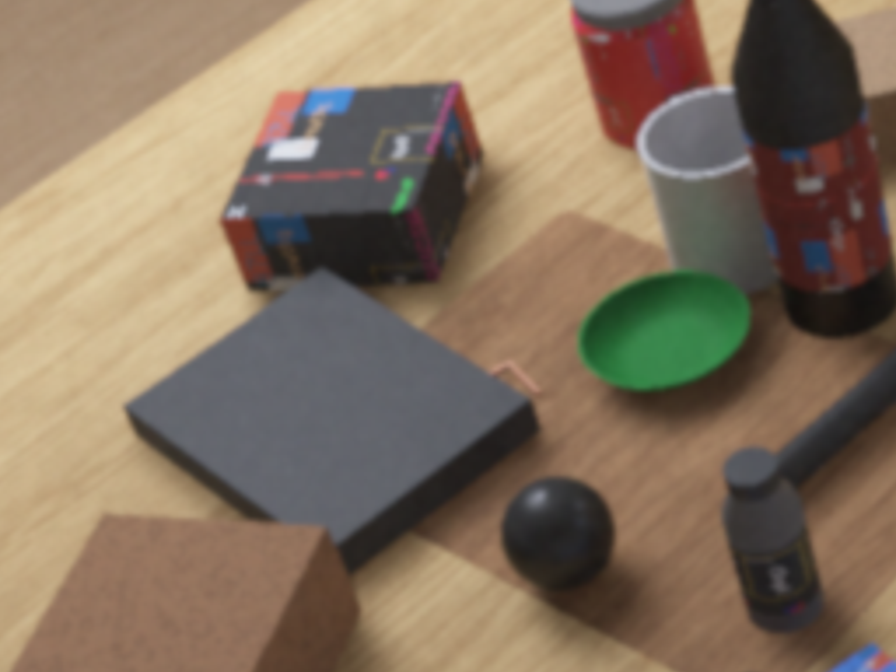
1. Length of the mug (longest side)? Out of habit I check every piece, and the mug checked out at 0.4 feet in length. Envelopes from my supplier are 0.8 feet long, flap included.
0.4 feet
